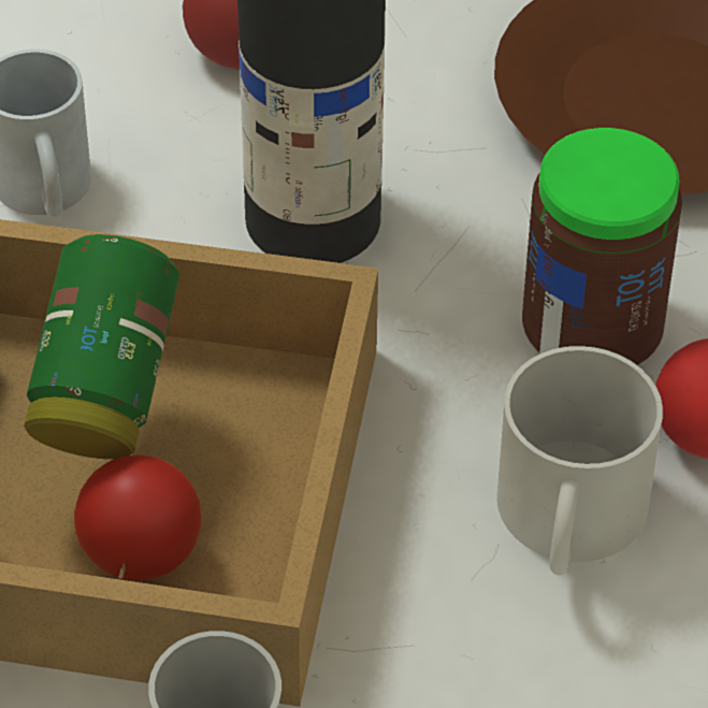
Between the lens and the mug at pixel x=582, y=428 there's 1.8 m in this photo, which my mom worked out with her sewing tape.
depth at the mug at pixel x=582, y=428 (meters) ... 1.8
